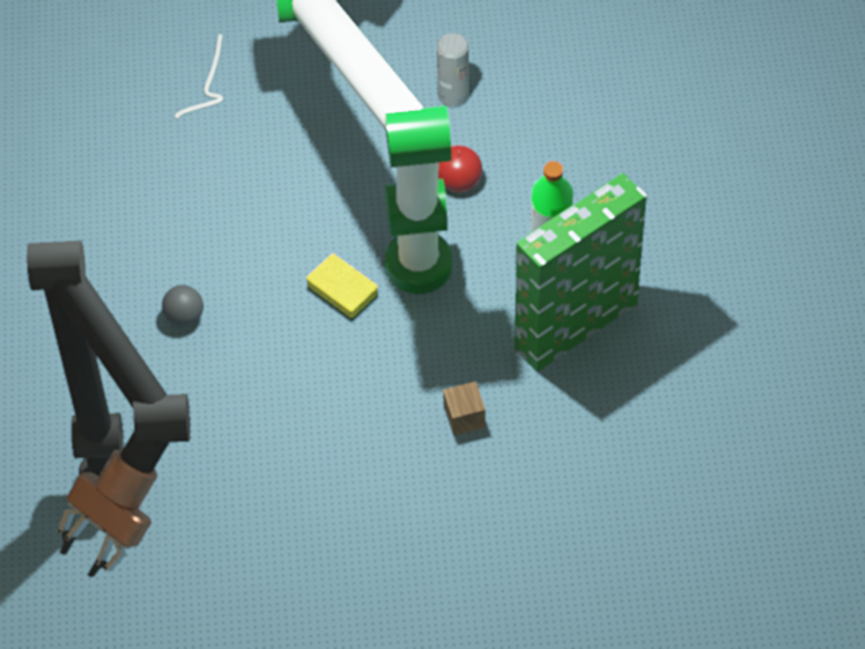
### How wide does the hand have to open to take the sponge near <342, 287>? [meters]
0.07m

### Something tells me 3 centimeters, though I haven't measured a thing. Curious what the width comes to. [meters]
0.07m

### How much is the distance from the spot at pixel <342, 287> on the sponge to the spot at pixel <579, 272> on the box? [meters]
0.42m

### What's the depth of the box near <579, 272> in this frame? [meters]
3.85m

